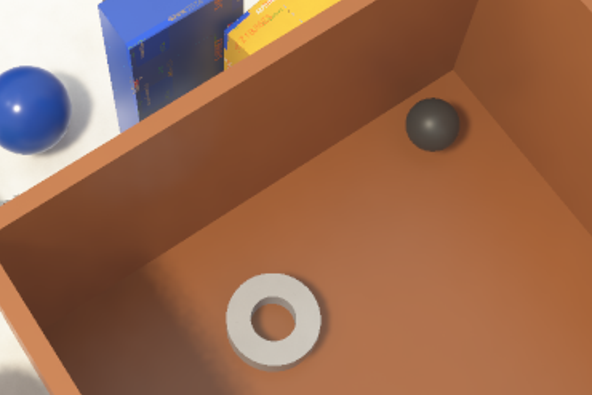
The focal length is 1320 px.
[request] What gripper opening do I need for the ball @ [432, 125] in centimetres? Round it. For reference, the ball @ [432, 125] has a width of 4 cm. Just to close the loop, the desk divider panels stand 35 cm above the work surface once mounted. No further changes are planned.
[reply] 4 cm
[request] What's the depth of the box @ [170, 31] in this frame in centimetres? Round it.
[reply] 86 cm
